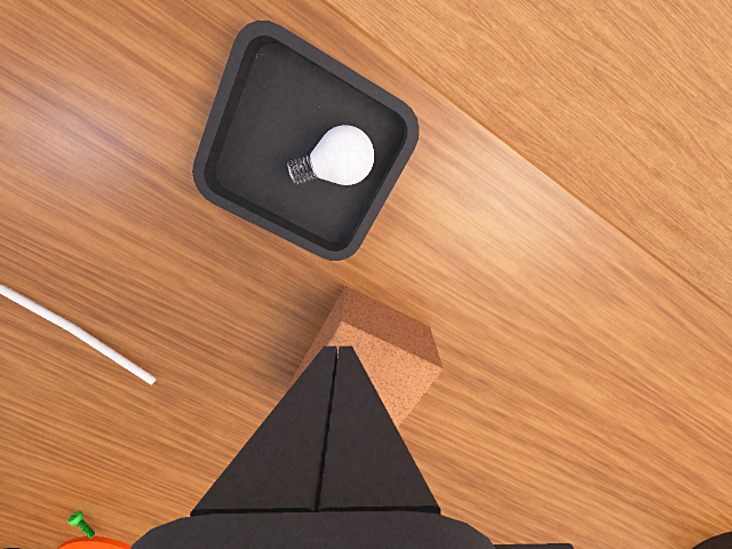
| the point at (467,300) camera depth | 21 cm |
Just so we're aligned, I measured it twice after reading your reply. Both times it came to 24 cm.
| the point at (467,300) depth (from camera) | 24 cm |
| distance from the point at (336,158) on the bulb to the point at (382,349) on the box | 11 cm |
